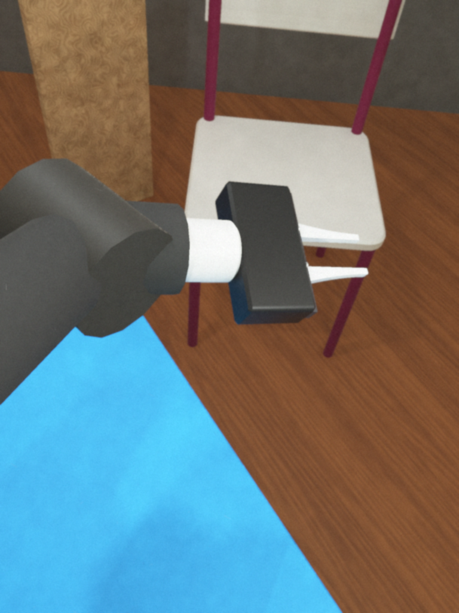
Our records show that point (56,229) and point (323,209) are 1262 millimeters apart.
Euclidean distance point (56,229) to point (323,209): 1262 millimeters
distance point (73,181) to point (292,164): 1327 millimeters
